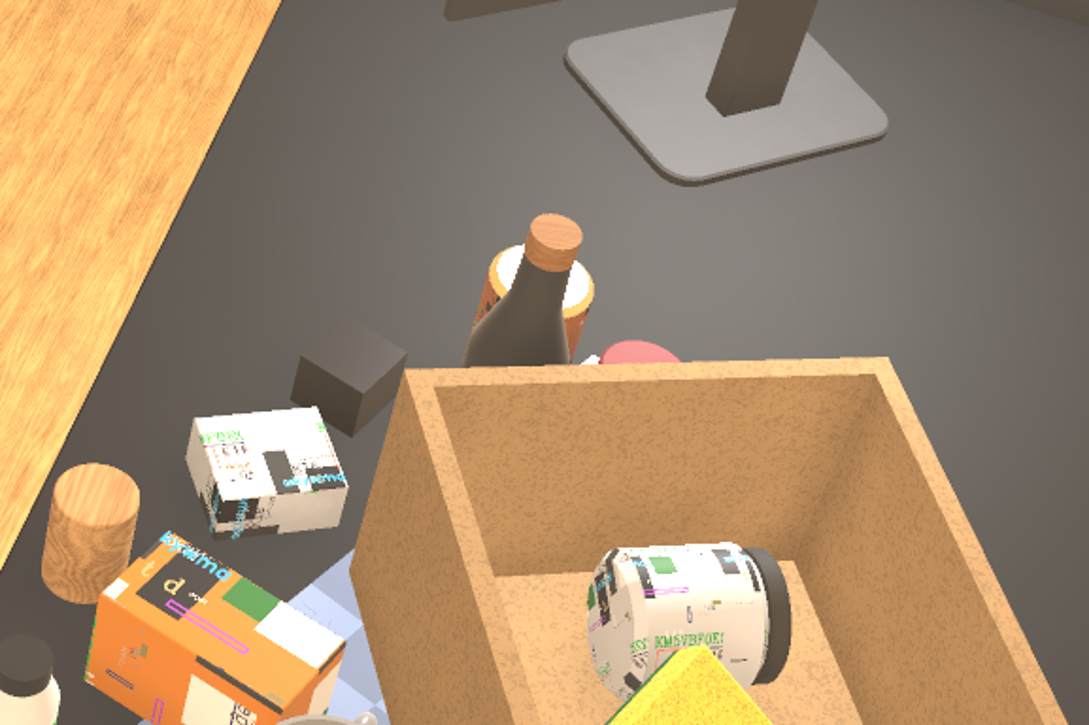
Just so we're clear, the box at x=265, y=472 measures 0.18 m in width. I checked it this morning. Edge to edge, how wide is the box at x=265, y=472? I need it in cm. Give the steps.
Actual size: about 18.0 cm, as given
There's nothing to calculate: the width is 18.0 cm.
